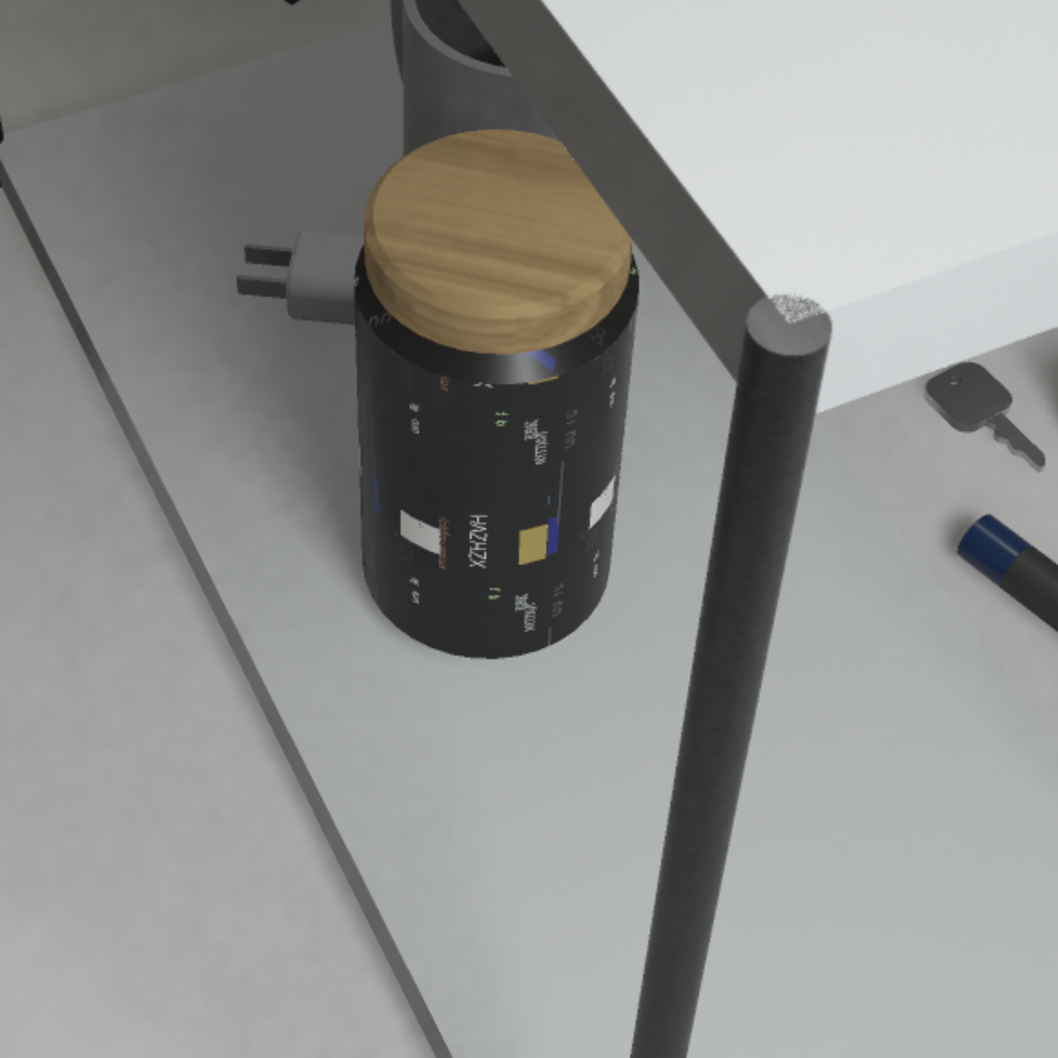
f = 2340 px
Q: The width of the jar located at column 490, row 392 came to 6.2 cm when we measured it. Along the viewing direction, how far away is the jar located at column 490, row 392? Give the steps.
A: Real span ≈ 6.2 cm (from the question)
Opposite edges: (357, 394), (627, 394)
Span in pixels = 627 - 357 = 270 px
Depth = focal length · real span / span in pixels = 2340 · 6.2 / 270 = 53.7 cm
